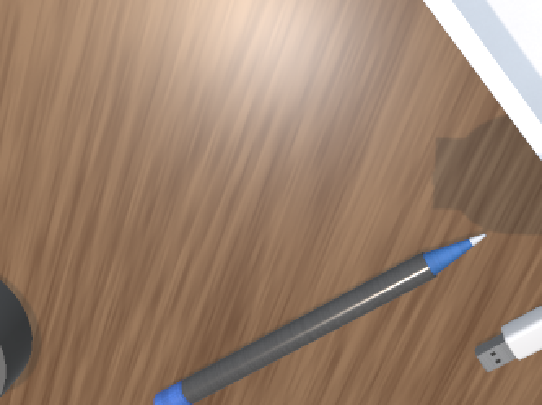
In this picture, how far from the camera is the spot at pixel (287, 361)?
Close to 25.6 centimeters.
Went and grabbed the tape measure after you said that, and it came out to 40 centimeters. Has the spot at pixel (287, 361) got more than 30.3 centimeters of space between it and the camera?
yes
